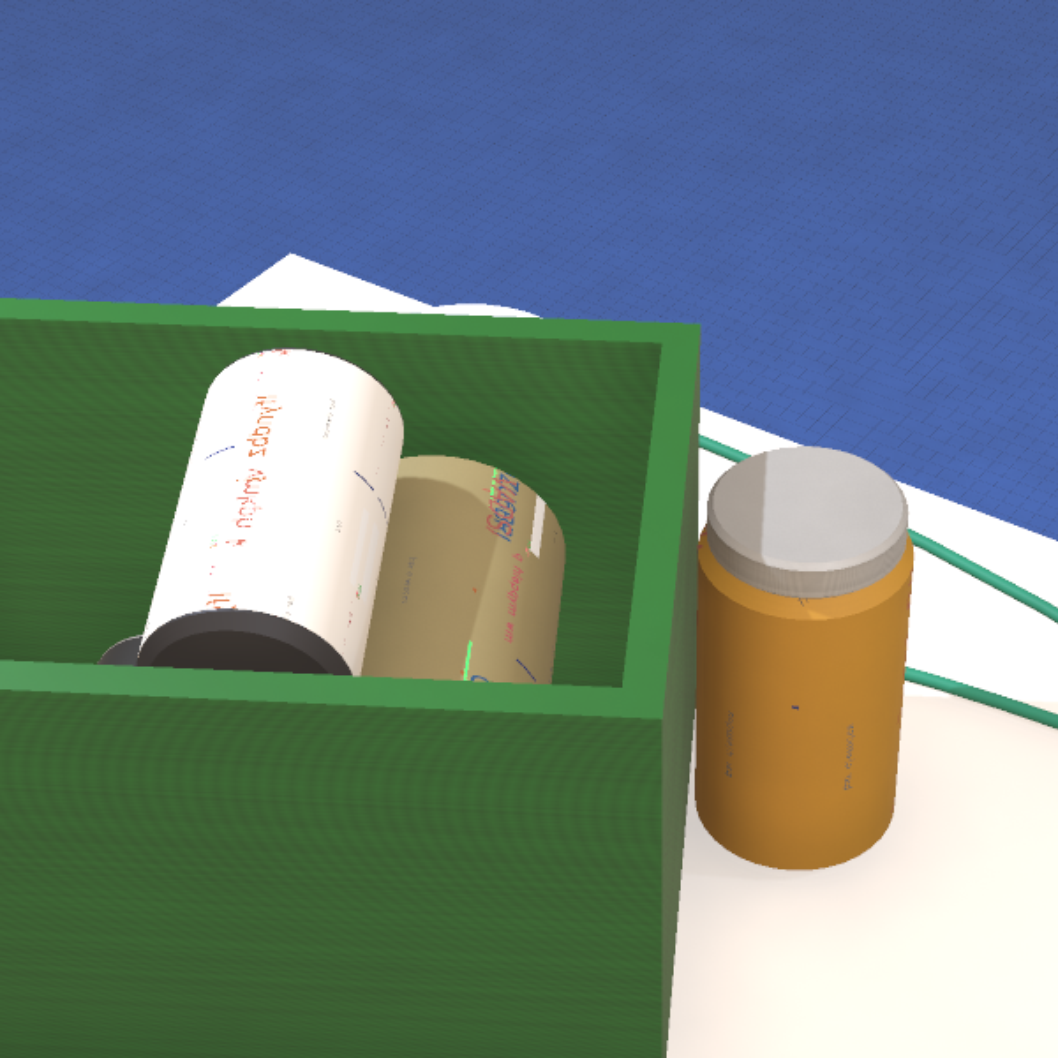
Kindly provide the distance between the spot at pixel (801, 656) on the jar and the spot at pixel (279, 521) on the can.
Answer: My estimate is 18.1 centimetres.
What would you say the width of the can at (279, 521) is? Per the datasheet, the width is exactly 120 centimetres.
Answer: About 6.5 centimetres, going by the photo. Is 120 centimetres a typo?
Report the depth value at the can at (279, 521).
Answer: It's roughly 77.7 centimetres from the lens.
